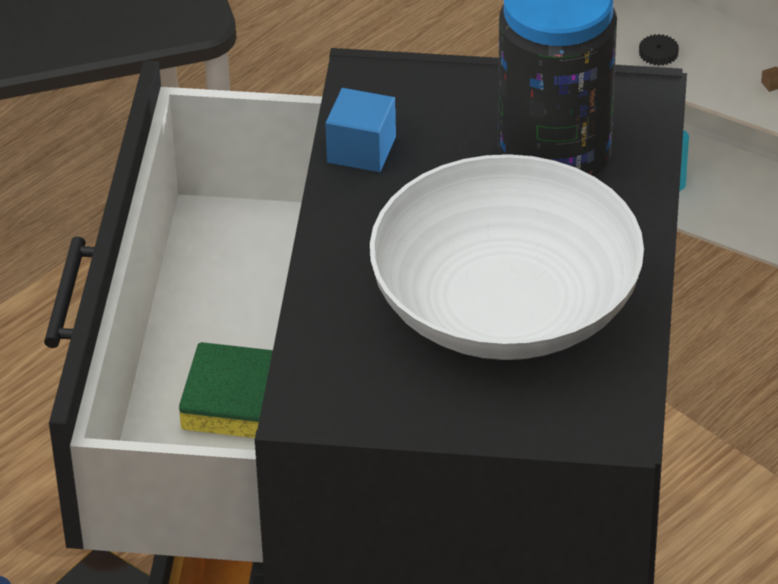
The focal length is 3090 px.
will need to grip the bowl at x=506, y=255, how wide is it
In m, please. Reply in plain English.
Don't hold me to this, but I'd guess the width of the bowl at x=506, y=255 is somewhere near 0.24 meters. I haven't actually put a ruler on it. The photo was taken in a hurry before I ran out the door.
About 0.18 meters across.

